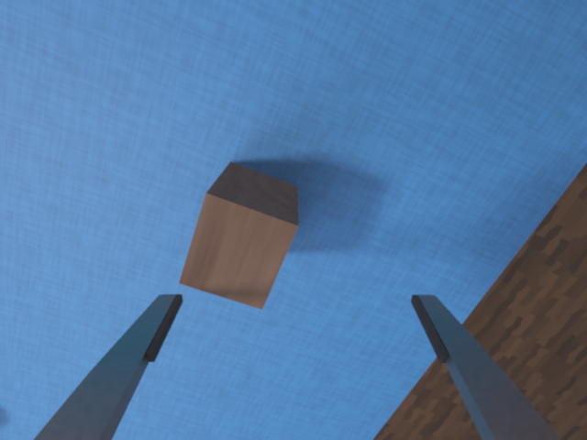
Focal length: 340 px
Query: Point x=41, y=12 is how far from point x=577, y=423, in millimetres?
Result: 1974 millimeters
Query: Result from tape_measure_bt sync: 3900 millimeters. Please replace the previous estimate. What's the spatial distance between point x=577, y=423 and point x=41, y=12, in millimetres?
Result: 3900 millimeters
